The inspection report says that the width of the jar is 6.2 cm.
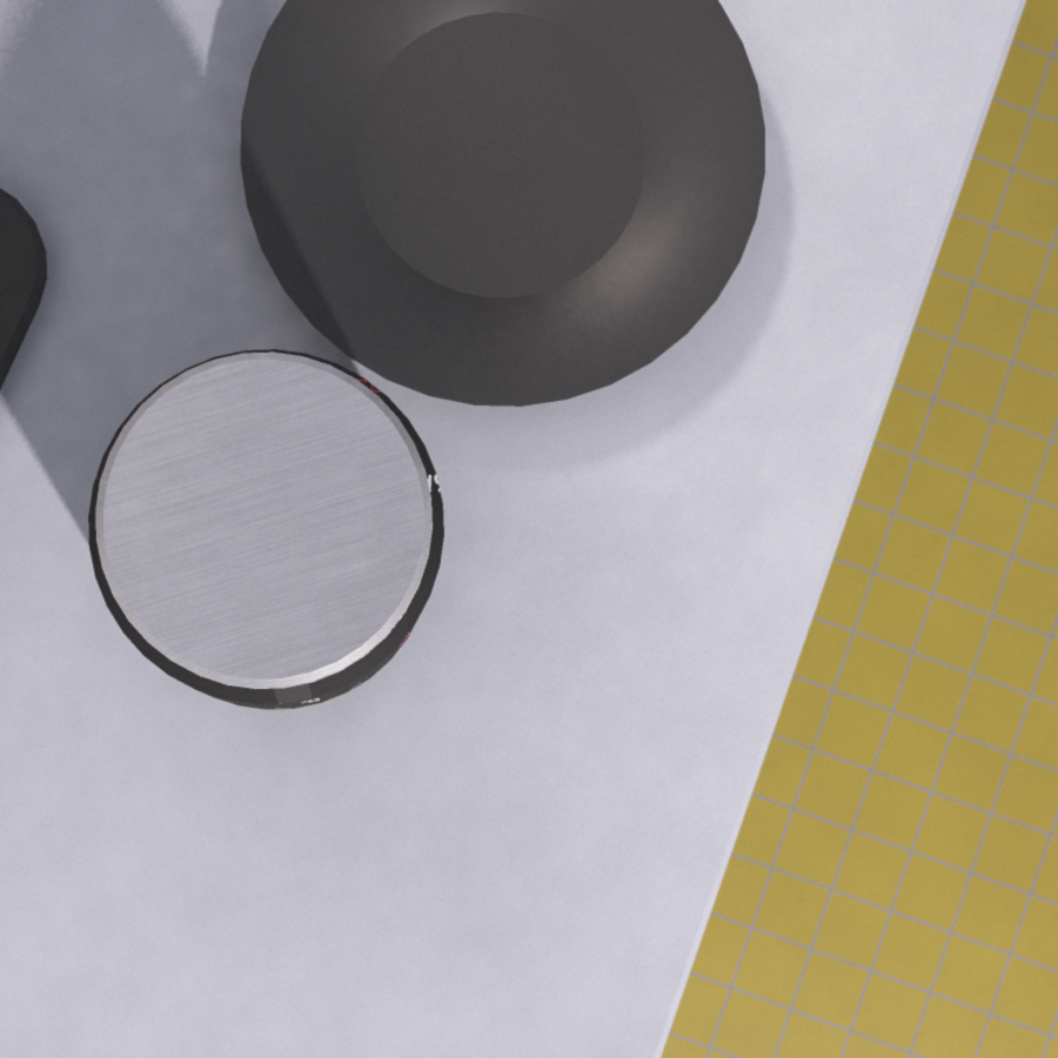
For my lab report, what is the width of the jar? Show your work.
True span = 6.2 cm, as given
No estimate is needed, so the answer is 6.2 cm.
